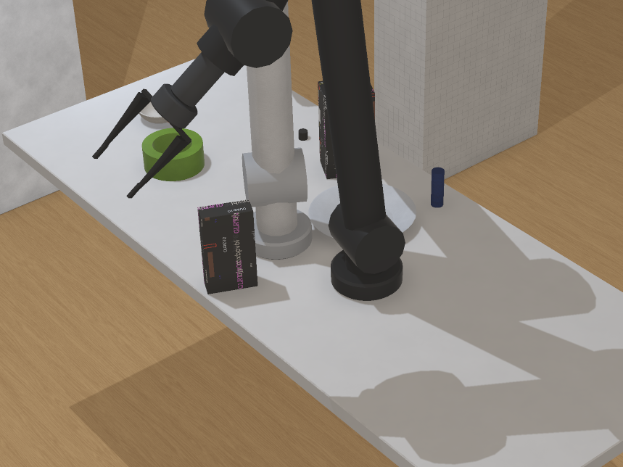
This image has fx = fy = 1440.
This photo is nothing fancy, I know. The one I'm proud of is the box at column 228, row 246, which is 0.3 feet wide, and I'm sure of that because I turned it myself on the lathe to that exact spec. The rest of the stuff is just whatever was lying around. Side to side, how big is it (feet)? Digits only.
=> 0.3
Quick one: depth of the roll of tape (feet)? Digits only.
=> 9
